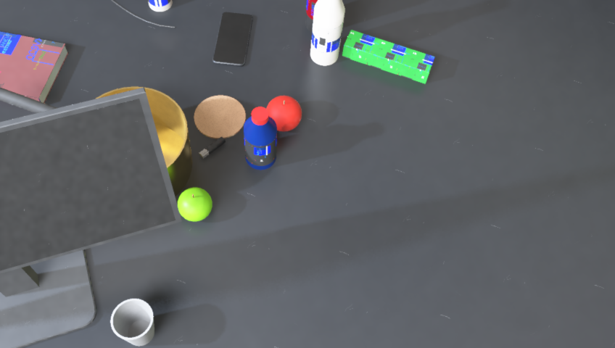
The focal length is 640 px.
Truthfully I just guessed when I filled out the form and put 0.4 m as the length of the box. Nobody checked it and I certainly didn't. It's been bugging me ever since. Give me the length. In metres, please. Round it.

Roughly 0.18 m.

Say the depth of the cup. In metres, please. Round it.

Roughly 1.08 m.

